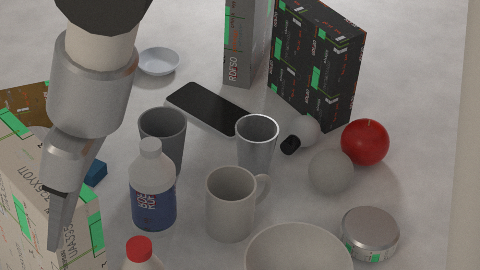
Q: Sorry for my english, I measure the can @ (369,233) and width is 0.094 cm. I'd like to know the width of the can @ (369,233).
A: 0.094 cm can't be right. It looks like about 8.3 cm.
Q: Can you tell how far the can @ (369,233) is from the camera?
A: 98.9 cm.
